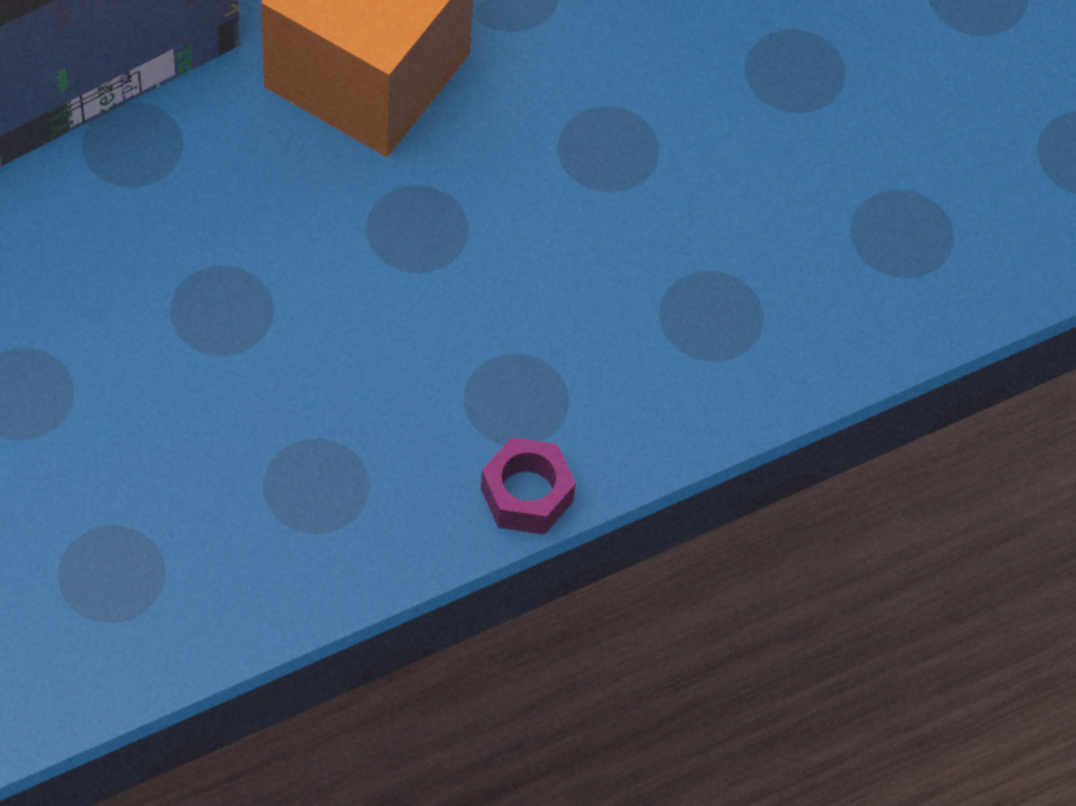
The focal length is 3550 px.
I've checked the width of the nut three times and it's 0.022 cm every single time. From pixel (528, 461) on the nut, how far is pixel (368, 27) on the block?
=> approx. 0.114 m
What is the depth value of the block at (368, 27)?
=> approx. 0.864 m
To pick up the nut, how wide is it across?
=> Roughly 0.022 m. The 0.022 cm figure must have the wrong number or unit.
